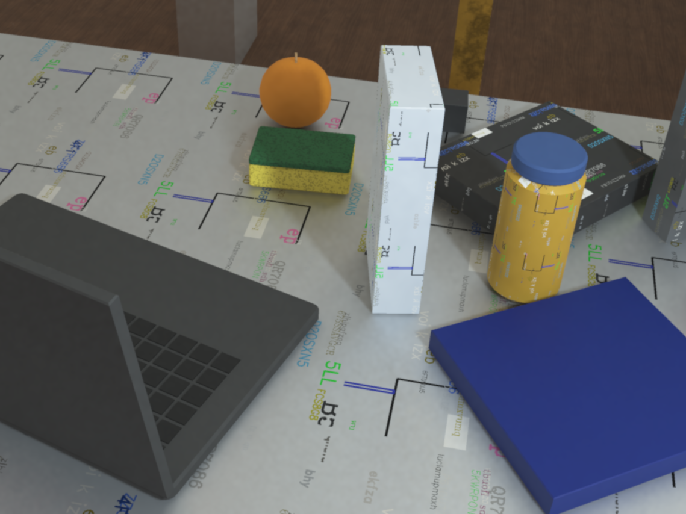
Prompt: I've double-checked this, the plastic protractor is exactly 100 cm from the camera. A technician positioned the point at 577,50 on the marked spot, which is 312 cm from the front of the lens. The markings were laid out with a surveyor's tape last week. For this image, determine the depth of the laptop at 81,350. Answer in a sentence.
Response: The depth is 54 cm.

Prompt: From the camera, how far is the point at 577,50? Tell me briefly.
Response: From what you told me, 312 cm.

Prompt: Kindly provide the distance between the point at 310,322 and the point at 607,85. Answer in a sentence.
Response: I get 241 cm.

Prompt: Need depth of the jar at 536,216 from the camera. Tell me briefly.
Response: 74 cm.

